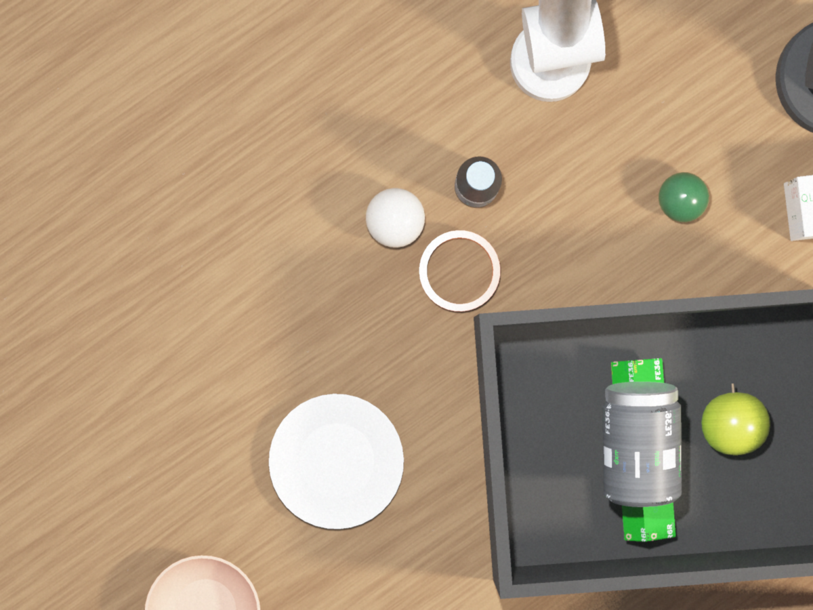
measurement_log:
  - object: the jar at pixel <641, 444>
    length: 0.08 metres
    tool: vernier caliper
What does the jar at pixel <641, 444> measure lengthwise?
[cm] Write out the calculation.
Real span = 8.0 cm (given)
No estimate is needed, so the answer is 8.0 cm.
